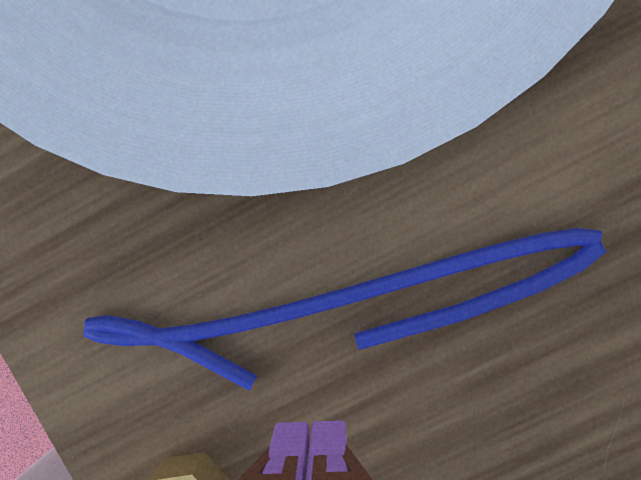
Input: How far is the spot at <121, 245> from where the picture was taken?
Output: About 6.1 inches from the camera.
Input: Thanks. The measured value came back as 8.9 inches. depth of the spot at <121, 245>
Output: It's 8.9 inches.
